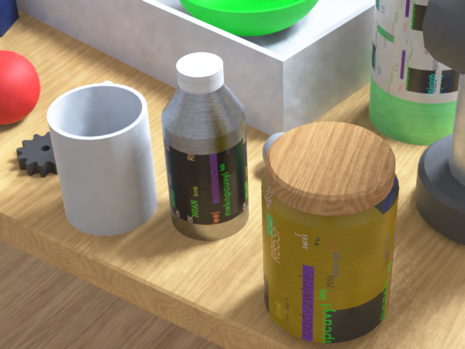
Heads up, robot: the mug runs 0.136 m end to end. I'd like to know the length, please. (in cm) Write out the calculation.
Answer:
True span = 13.6 cm (from the question)
Answer: 13.6 cm
